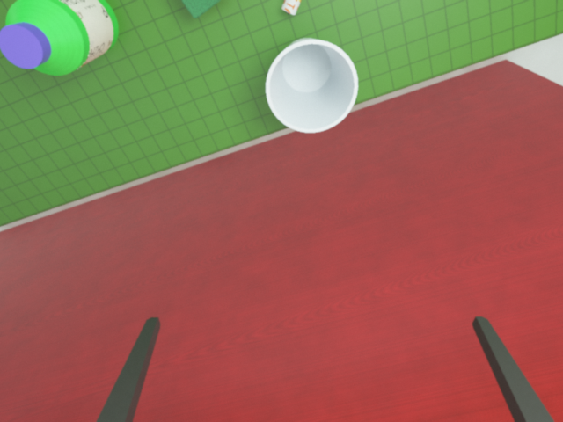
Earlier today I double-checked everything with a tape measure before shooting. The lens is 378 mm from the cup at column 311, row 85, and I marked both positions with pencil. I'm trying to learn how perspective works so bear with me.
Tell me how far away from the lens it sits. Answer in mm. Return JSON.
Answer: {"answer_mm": 378}
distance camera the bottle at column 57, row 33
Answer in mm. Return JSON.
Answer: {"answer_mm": 275}
